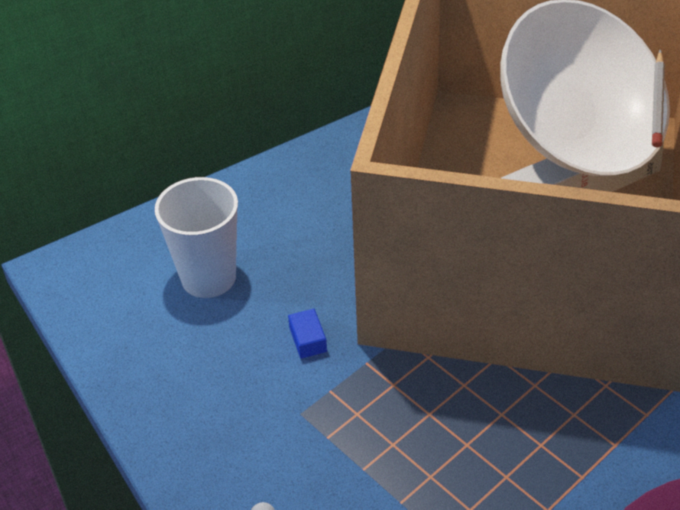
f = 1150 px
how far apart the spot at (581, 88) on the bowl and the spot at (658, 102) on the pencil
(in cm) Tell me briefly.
About 8.3 centimeters apart.
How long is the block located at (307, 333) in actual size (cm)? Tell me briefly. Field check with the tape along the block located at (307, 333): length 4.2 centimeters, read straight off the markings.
The stated value is 4.2 centimeters.
